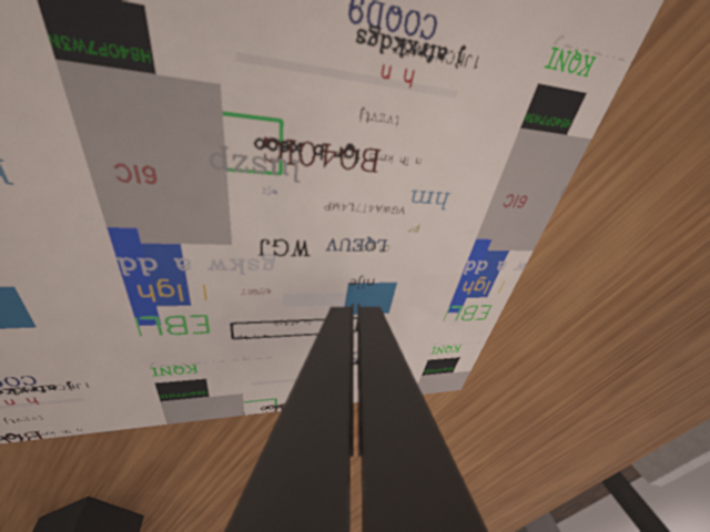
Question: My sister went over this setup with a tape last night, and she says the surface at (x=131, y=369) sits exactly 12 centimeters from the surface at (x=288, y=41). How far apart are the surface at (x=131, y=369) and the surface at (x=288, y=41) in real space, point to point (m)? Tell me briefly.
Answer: It comes to 0.12 m.

